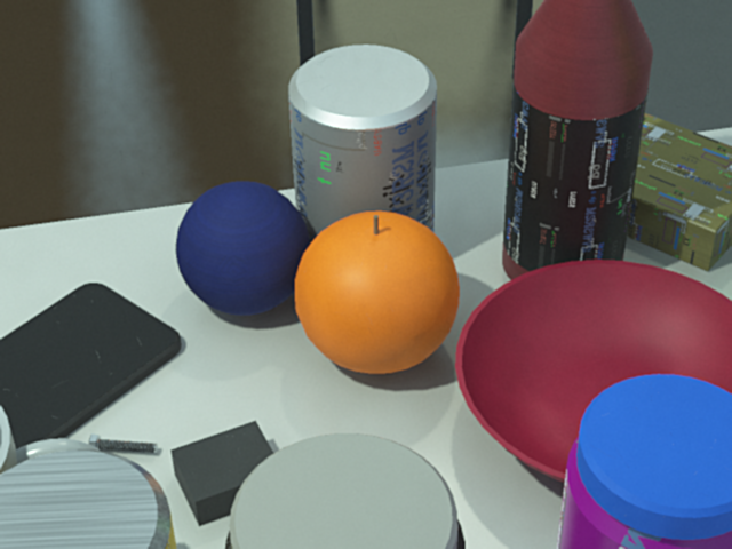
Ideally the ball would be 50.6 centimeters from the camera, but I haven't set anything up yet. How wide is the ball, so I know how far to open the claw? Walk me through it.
Distance ≈ 66.9 cm
Opposite edges: (179, 226), (298, 266)
Span in the image = √((298 - 179)² + (266 - 226)²) = 126 px
Focal length ≈ 1340 px
Physical span = distance · span in the image / focal length = 66.9 · 126 / 1340 = 6.3 cm
